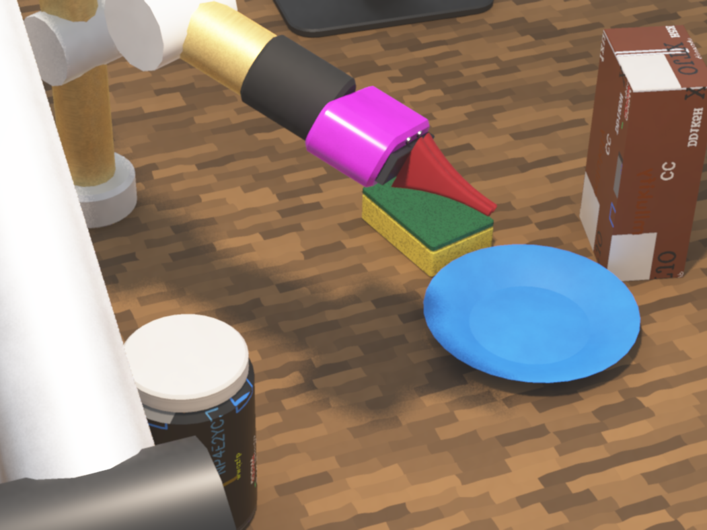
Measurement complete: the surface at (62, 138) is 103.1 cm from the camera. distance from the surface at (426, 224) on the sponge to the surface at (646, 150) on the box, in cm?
14.5 cm

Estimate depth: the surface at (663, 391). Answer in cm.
94.6 cm

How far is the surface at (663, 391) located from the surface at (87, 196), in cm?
37.7 cm

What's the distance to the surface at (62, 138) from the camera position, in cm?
103.1 cm

